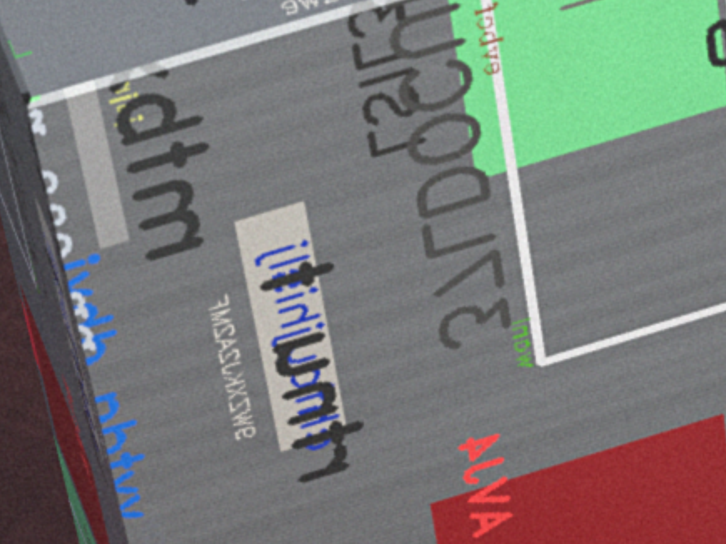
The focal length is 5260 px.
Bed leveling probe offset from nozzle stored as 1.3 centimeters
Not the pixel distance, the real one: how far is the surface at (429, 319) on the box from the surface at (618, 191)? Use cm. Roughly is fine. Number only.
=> 3
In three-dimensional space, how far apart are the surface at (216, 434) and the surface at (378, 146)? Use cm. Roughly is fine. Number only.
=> 5
